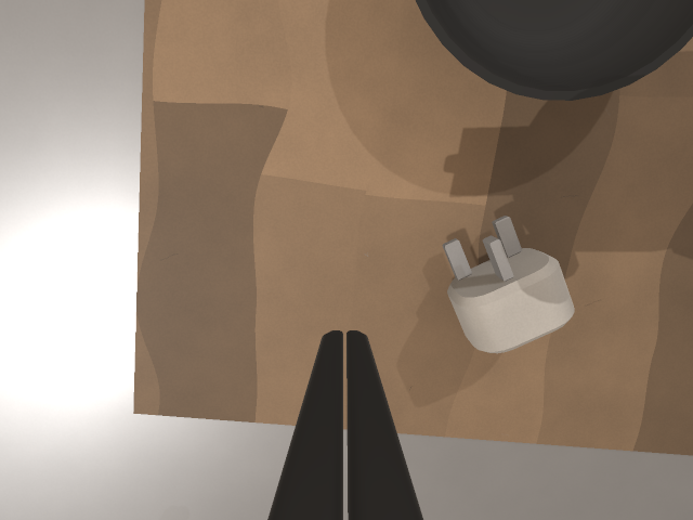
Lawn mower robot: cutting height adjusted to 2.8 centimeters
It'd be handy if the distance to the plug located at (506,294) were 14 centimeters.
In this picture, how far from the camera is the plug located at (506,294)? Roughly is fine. 17 centimeters
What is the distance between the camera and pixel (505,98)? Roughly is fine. 18 centimeters
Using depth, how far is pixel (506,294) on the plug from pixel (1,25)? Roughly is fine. 20 centimeters
